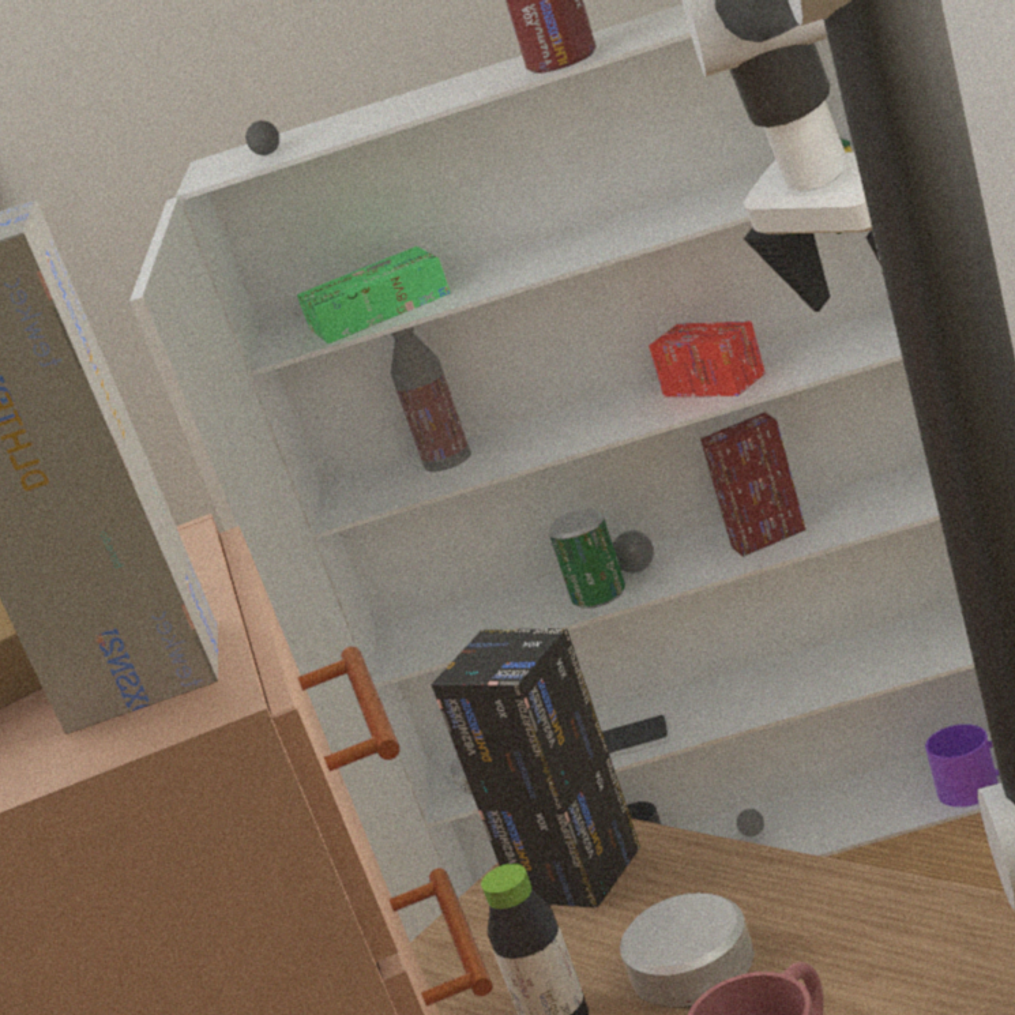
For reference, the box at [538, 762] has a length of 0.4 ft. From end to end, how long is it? 0.4 ft
